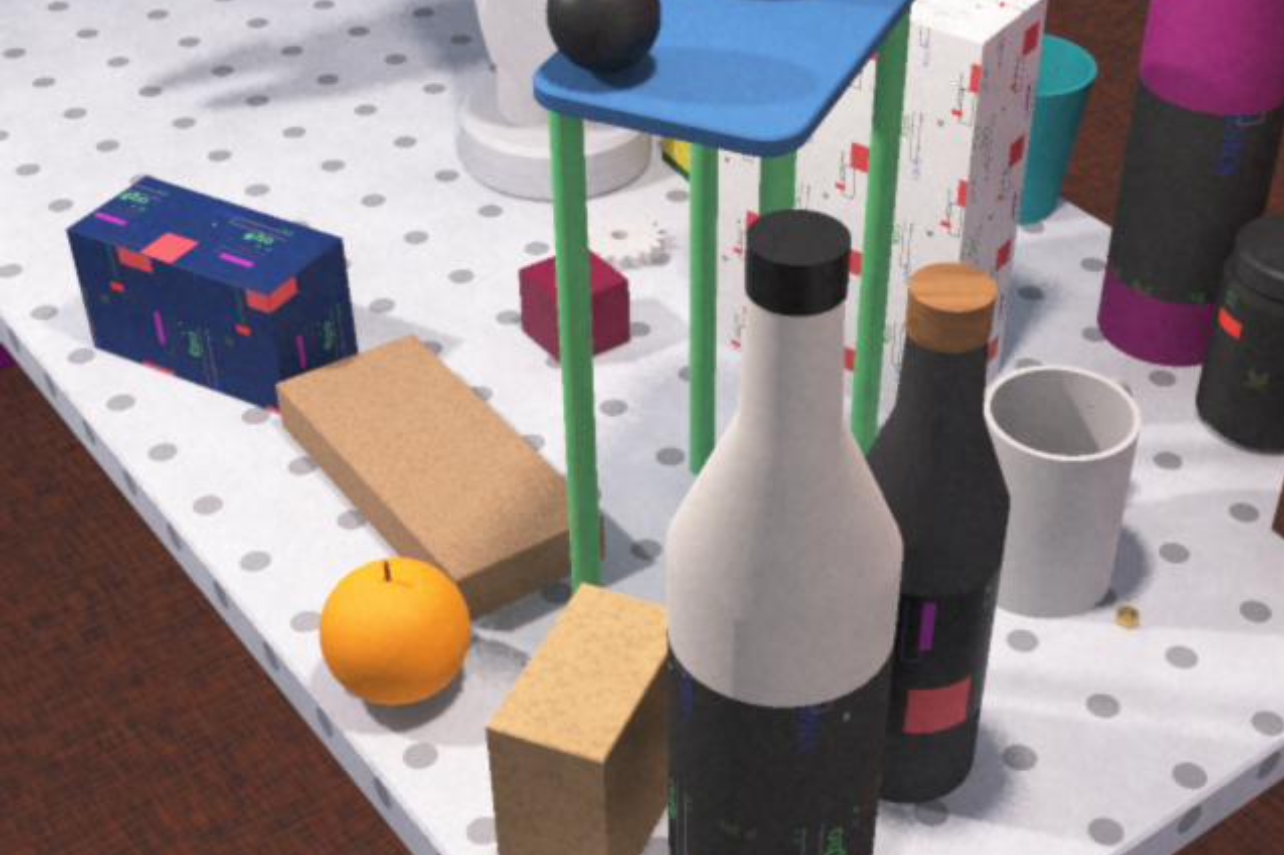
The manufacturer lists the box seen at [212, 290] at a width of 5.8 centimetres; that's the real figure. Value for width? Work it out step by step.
Actual span = 5.8 cm, as given
Answer: 5.8 cm
